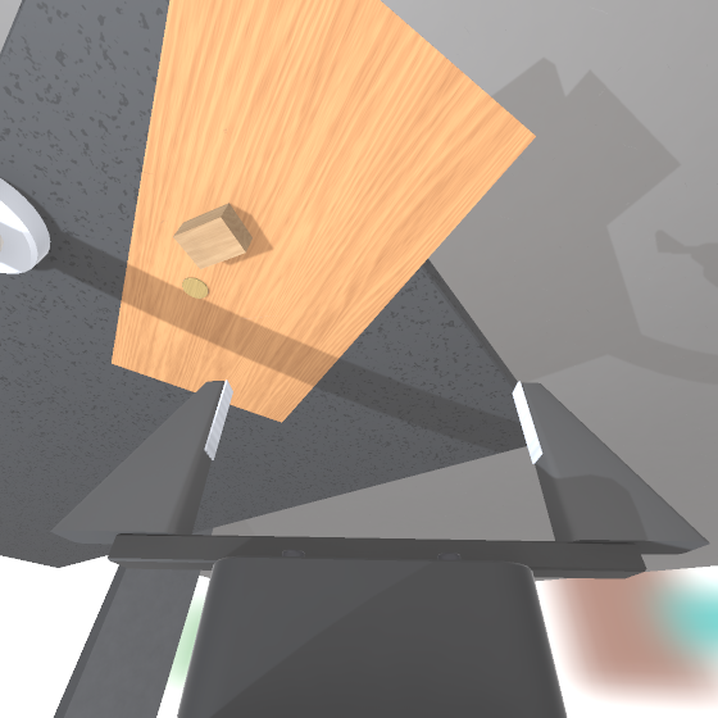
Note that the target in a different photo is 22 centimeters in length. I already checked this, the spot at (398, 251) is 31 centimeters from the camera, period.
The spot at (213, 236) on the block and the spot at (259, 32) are 13 centimeters apart.
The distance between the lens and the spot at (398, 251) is 31 centimeters.
